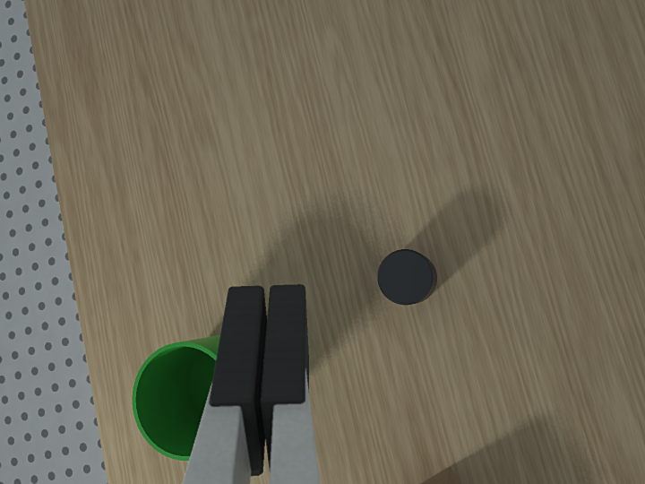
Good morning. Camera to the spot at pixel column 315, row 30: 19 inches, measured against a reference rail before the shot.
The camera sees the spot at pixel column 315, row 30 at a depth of 19 inches.
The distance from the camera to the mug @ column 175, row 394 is 18.1 inches.
